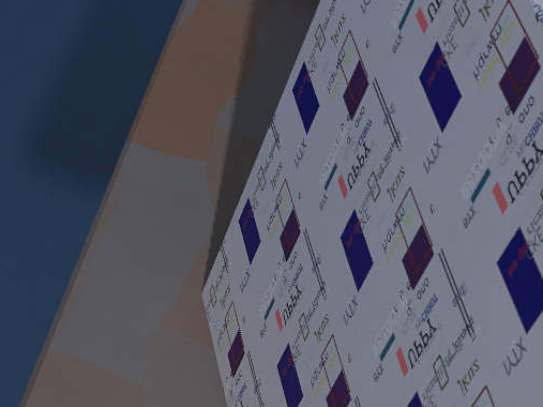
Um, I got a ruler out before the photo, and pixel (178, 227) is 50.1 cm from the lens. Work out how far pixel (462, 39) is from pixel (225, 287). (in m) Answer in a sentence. I get 0.174m.
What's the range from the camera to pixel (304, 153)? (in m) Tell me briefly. Depth: 0.394m.
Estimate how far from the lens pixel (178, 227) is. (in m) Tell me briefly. Depth: 0.501m.
